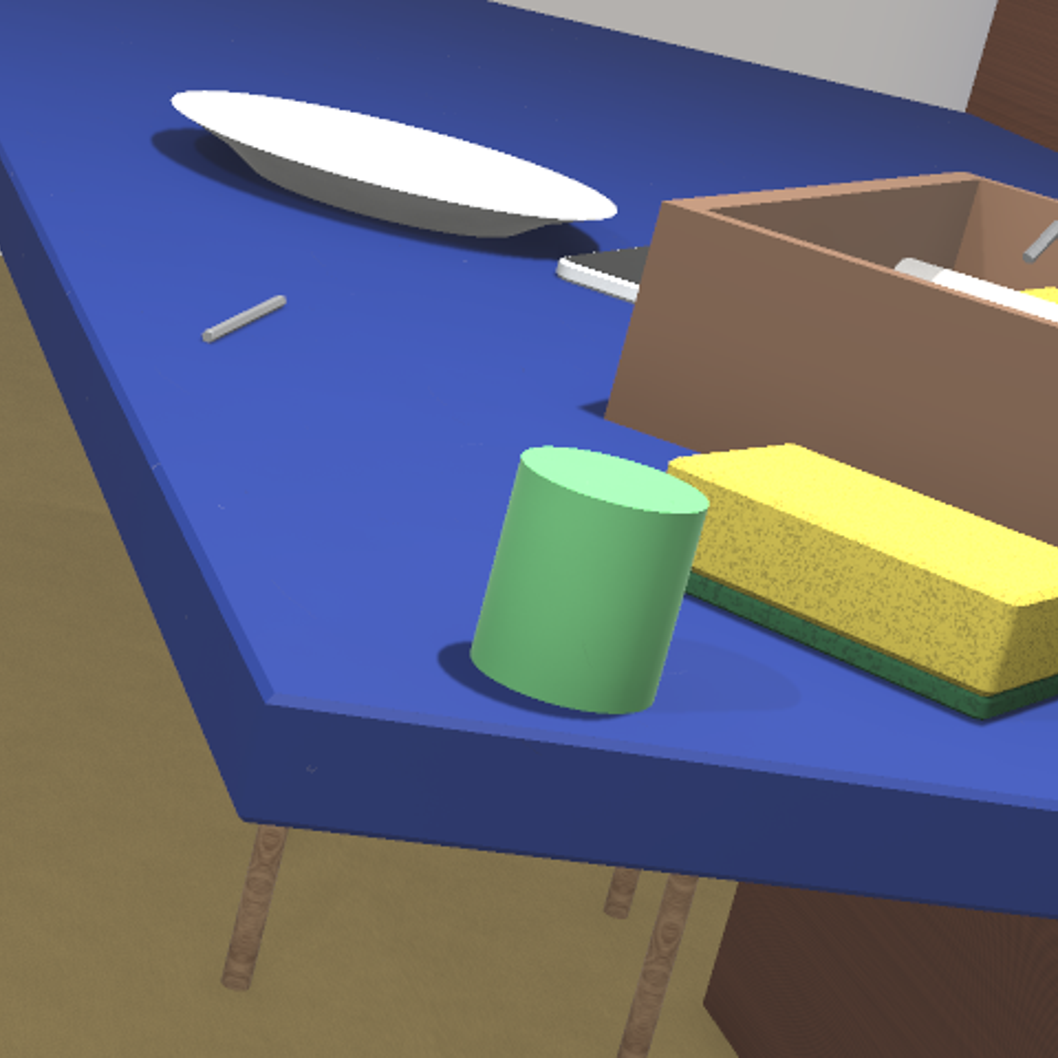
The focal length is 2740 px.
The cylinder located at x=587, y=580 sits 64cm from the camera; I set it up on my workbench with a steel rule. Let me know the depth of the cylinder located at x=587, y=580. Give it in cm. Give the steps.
Distance from the camera ≈ 64.0 cm (from the question)
No estimate is needed, so the answer is 64.0 cm.
